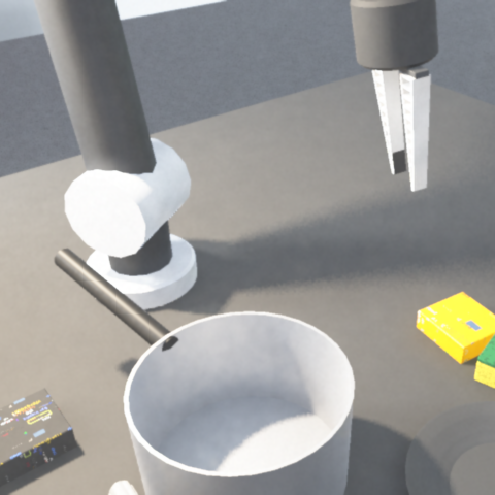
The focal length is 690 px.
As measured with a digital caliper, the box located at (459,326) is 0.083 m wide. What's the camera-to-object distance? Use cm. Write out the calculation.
Actual span ≈ 8.3 cm, as given
Opposite edges: (436, 304), (485, 345)
Apparent span = √((485 − 436)² + (345 − 304)²) = 64 px
Depth = focal length × actual span ÷ apparent span = 690 × 8.3 ÷ 64 = 89.5 cm
